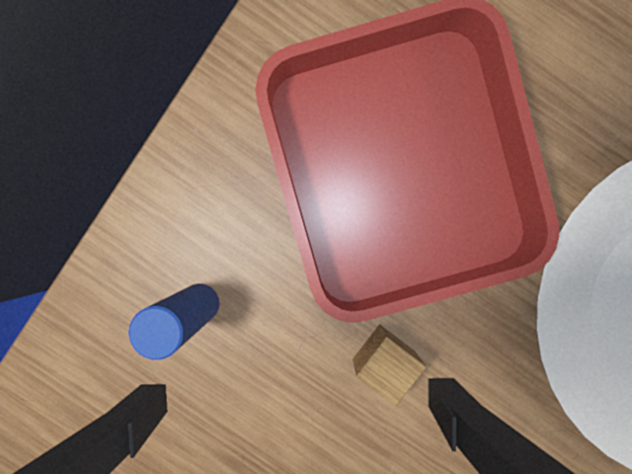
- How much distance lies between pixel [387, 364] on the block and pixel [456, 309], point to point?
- 7.2 cm
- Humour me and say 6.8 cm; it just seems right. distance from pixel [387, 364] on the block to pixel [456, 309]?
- 7.2 cm
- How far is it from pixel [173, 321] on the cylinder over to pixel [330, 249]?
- 12 cm
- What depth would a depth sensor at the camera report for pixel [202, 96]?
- 27.6 cm
